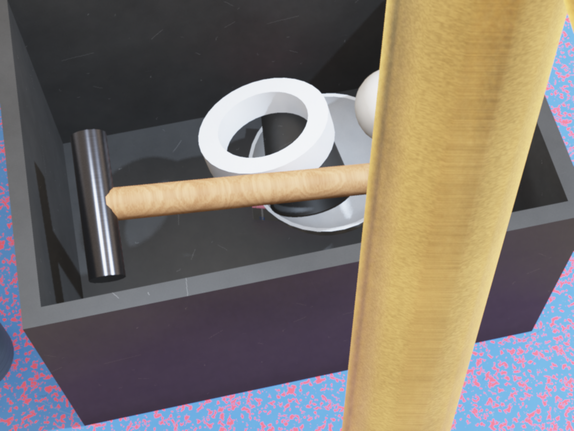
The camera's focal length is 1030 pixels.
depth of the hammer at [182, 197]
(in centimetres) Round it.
76

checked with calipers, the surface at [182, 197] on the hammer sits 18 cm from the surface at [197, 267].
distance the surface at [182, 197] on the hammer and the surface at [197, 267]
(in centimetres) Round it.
18

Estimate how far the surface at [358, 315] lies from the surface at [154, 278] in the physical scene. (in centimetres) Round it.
44

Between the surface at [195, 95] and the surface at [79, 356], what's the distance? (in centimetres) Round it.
31

